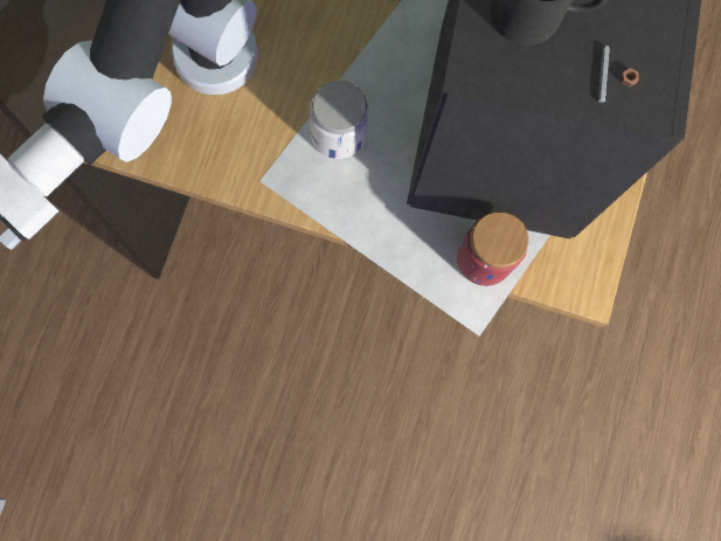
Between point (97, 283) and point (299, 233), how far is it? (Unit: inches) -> I'd say 21.6 inches.
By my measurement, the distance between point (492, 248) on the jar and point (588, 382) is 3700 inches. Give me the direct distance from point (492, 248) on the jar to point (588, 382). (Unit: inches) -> About 45.1 inches, going by the photo. Is 3700 inches a typo?
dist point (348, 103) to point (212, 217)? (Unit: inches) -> approx 43.4 inches
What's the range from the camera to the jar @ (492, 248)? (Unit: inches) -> 46.8 inches.
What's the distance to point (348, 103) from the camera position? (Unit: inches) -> Maybe 48.8 inches.
